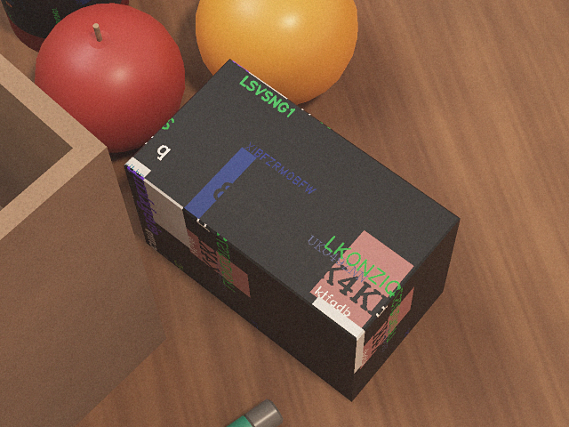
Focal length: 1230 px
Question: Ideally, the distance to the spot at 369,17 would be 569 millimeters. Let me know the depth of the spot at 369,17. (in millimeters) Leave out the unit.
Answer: 611

